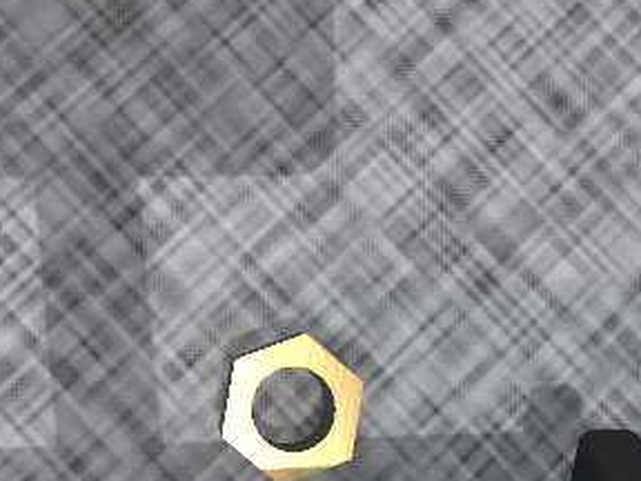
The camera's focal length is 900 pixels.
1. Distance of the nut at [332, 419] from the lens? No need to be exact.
0.13 m
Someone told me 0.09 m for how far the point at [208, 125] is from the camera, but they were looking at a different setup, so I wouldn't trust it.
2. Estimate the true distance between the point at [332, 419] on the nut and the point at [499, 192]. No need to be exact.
0.05 m
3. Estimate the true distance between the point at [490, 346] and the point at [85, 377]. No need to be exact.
0.06 m
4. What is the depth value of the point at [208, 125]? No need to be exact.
0.14 m
